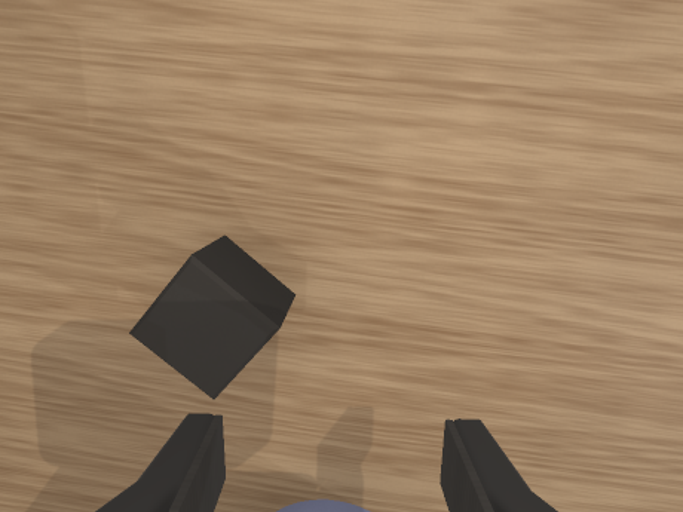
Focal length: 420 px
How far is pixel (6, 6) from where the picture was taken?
approximately 4.7 inches
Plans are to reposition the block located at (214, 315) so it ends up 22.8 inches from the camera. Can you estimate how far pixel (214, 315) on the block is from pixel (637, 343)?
approximately 5.1 inches
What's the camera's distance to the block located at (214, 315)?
approximately 4.2 inches
